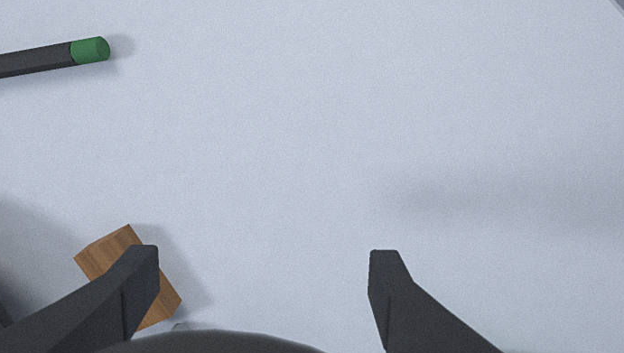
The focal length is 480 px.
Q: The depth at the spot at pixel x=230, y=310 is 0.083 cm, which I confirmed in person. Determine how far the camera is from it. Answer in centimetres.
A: It looks closer to 24.2 cm, so I'd double-check that 0.083 cm.
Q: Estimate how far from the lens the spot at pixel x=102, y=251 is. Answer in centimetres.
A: 22.2 cm.
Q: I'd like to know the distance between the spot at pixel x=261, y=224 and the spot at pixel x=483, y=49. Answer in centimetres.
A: 12.1 cm.
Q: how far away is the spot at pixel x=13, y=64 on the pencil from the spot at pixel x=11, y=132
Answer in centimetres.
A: 3.7 cm.
